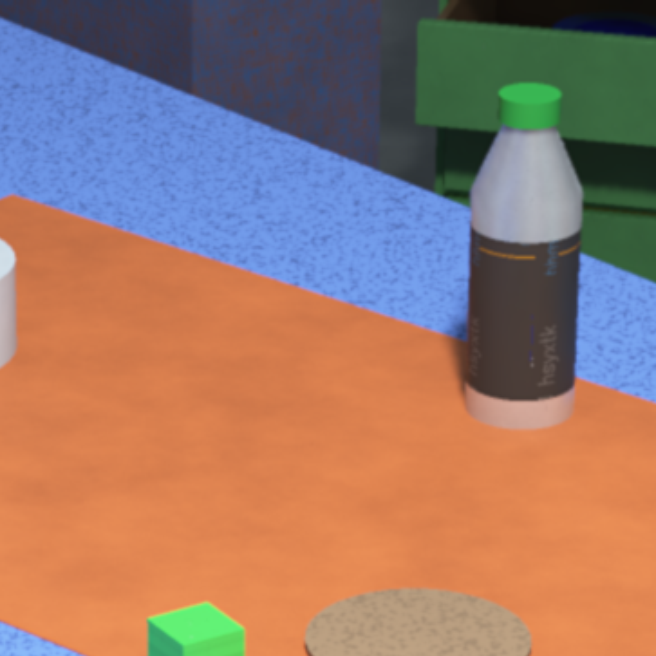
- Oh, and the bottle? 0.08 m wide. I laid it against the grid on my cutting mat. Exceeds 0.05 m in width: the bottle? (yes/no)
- Yes.
